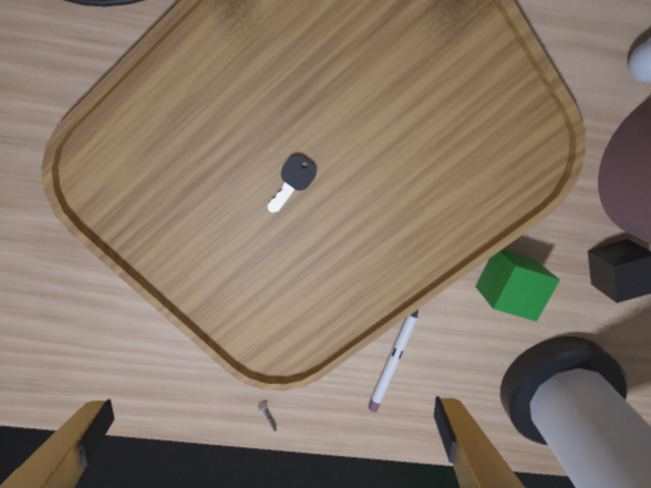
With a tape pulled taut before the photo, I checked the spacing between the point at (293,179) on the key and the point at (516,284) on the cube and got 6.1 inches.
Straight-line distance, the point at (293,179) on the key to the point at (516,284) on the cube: 6.1 inches.
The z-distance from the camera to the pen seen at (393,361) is 12.8 inches.
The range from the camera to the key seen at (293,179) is 10.7 inches.
